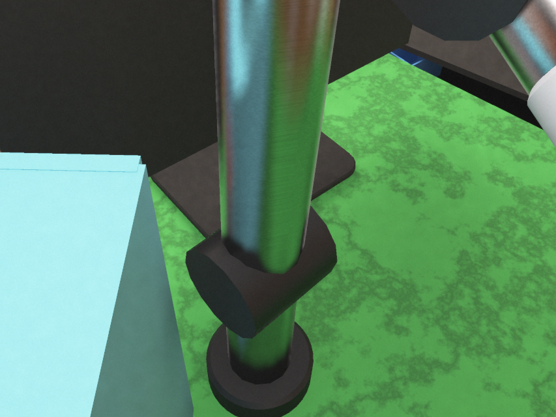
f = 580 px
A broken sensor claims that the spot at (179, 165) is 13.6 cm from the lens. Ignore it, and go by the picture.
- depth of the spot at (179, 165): 70.9 cm
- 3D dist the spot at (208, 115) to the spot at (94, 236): 36 cm
